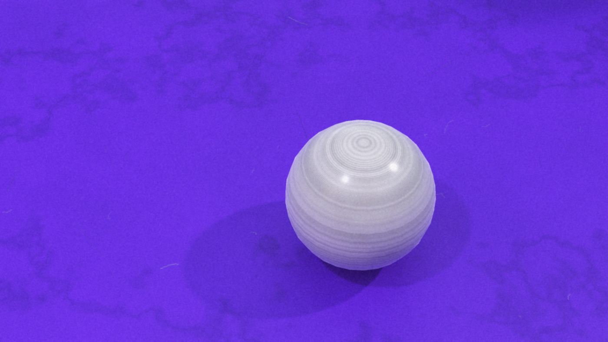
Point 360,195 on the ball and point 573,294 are 11.5 centimeters apart.
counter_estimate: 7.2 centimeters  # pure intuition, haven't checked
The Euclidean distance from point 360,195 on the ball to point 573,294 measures 11.5 centimeters.
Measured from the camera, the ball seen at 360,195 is 39.9 centimeters away.
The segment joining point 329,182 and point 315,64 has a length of 15.4 centimeters.
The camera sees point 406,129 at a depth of 50.8 centimeters.
